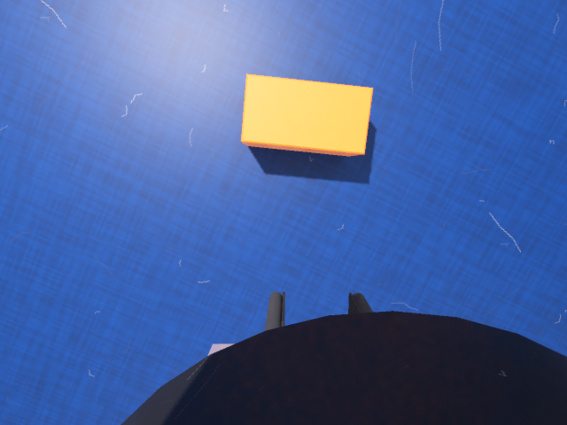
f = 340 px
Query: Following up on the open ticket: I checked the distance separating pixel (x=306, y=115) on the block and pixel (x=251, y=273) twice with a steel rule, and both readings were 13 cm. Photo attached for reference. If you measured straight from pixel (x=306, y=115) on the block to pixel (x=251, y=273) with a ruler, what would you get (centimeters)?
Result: 13 centimeters
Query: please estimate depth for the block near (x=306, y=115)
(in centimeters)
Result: 20.4 centimeters
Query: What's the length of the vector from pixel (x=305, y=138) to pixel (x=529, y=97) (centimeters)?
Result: 18.2 centimeters
